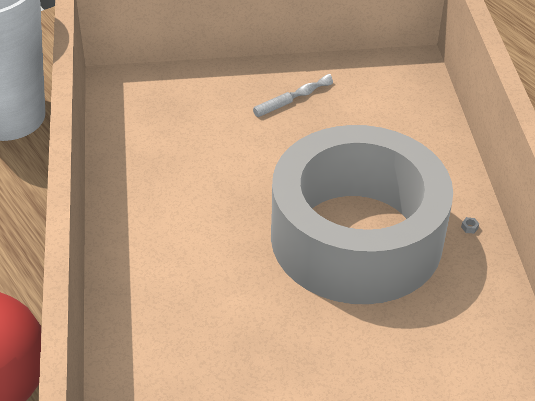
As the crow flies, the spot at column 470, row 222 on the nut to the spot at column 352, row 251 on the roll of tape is 11.6 cm.
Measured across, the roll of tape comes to 10.7 cm.
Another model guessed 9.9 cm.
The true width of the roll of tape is 10.7 cm.
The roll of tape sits 59.8 cm from the camera.
